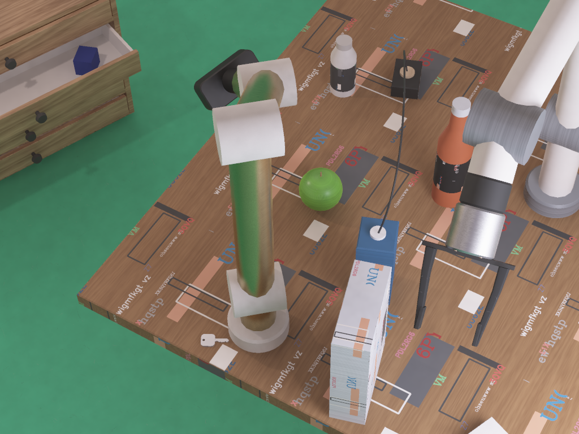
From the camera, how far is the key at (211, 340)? Roughly 1.89 m.
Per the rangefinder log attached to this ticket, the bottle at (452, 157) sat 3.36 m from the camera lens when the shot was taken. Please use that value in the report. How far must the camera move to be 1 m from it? 2.36 m.
